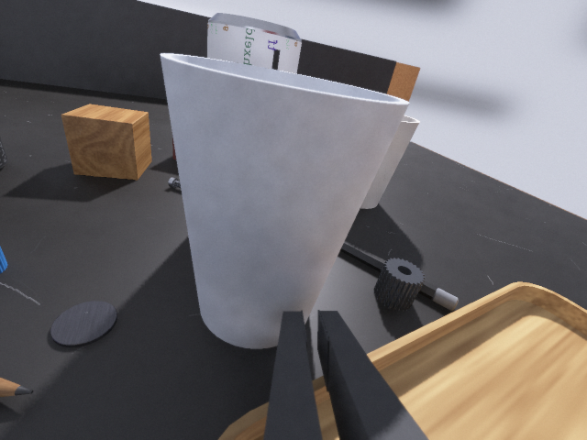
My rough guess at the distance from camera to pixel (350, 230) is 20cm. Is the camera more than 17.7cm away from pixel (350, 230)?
Yep
